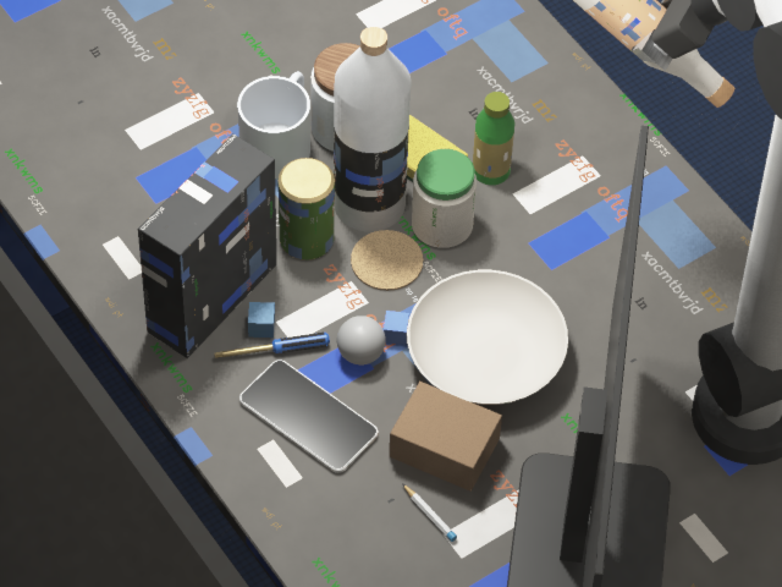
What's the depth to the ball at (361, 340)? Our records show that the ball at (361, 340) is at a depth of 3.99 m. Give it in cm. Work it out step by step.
Depth = 399.0 cm (given)
Answer: 399.0 cm
